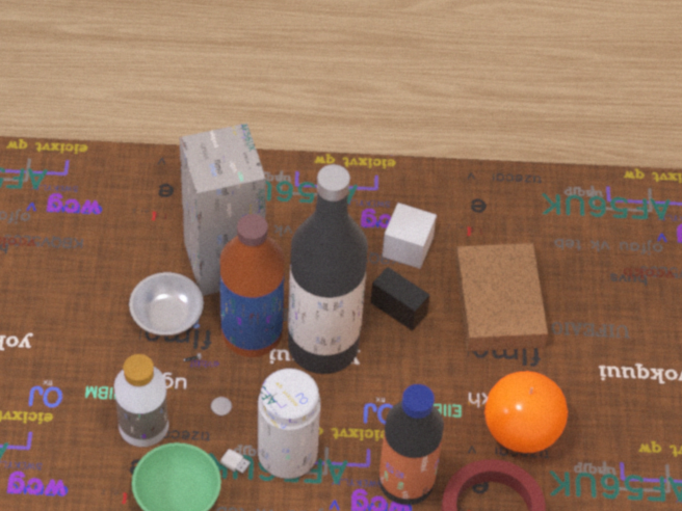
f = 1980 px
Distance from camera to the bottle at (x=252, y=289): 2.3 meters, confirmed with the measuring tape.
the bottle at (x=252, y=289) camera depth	2.3 meters.
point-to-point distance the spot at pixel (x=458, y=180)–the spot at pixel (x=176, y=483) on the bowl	0.6 meters.
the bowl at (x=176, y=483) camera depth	2.3 meters.
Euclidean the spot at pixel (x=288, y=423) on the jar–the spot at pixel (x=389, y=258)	0.4 meters.
